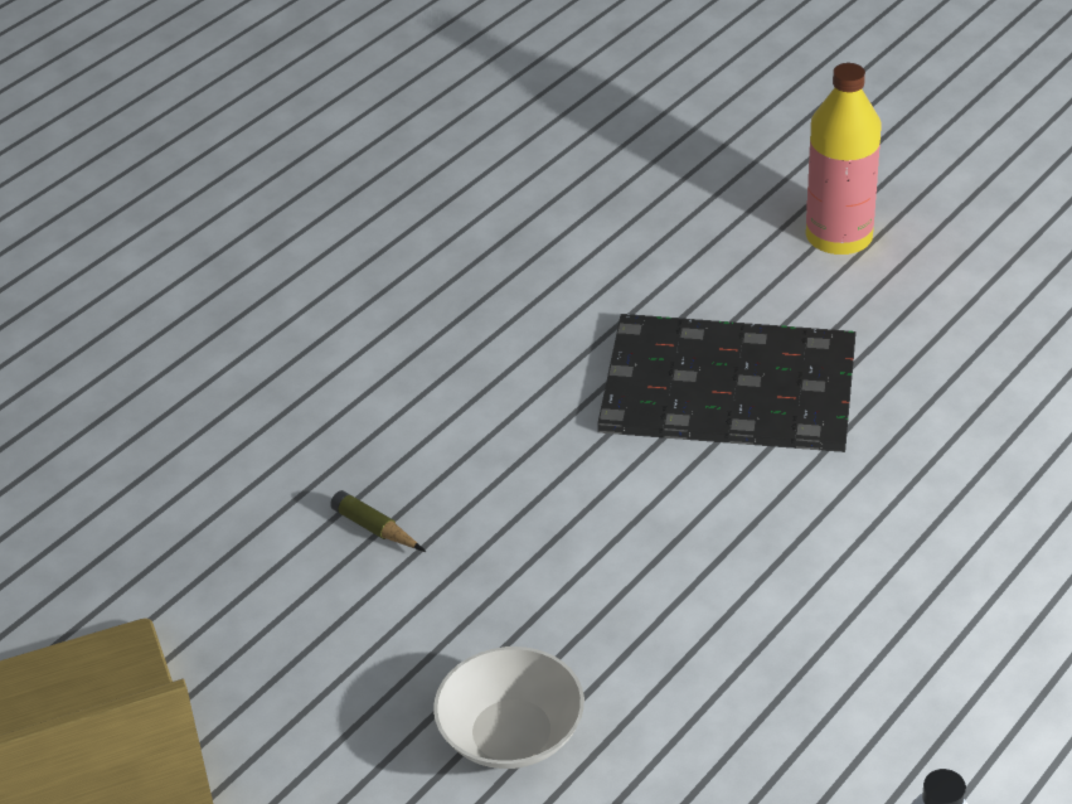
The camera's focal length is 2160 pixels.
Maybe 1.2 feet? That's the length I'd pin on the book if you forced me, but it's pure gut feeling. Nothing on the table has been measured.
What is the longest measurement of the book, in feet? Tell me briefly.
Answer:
Along its longest axis, the book measures 0.7 feet.
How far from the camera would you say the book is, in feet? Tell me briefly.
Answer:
The camera is separated from the book by 6.5 feet.
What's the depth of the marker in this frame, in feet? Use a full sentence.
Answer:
Along the camera's viewing axis, the marker is 6.1 feet out.
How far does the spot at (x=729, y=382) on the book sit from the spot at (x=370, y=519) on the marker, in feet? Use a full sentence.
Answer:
The vector from the spot at (x=370, y=519) on the marker to the spot at (x=729, y=382) on the book has a length of 1.2 feet.
